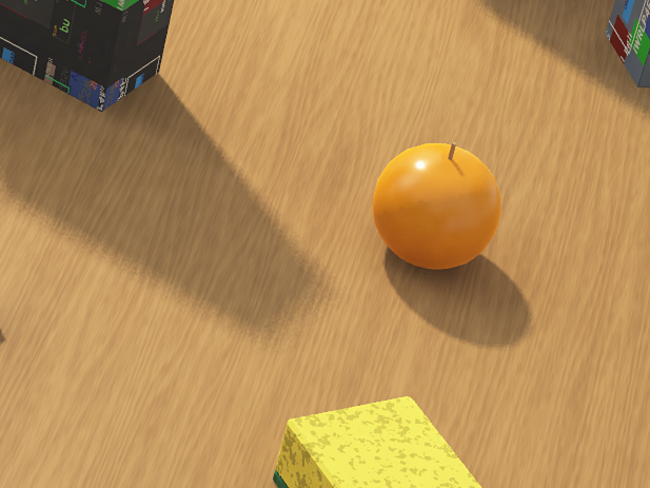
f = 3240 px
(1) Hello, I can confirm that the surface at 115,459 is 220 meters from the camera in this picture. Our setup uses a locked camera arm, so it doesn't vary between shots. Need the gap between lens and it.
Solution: I think there's been a mix-up: it looks like 1.59 meters, not 220 meters.
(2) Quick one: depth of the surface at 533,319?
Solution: 1.76 meters
